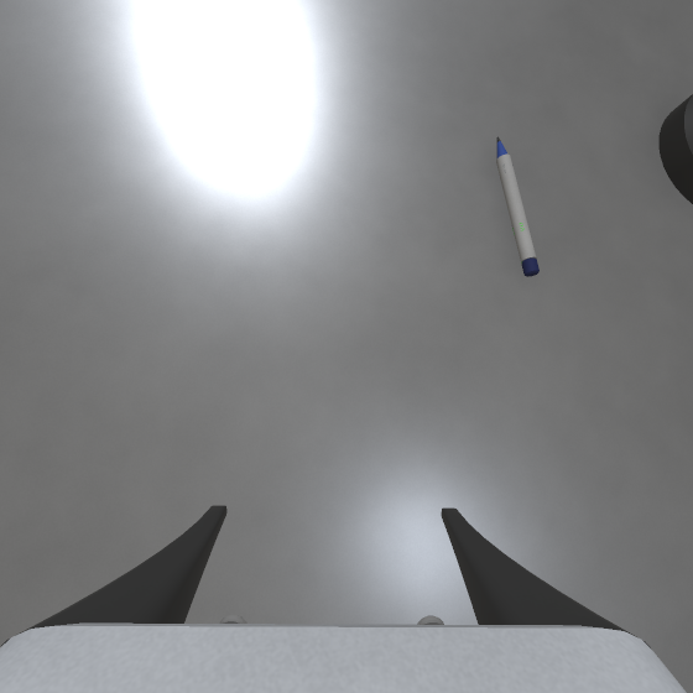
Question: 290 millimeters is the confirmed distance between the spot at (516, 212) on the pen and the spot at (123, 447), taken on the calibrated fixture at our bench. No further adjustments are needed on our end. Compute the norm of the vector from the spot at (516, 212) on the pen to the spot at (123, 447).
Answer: 290 millimeters

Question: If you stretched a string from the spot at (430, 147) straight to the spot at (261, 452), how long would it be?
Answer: roughly 240 millimeters

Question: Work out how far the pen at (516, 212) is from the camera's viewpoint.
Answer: roughly 269 millimeters

